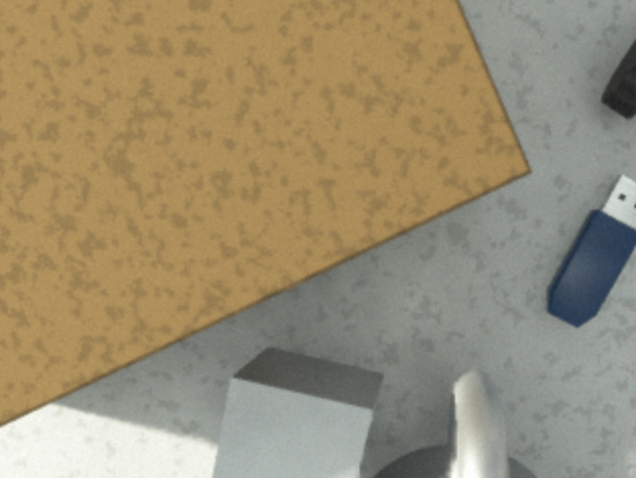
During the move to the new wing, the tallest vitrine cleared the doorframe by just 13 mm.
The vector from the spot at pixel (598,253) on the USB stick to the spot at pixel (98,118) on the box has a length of 128 mm.
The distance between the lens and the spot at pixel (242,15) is 115 mm.
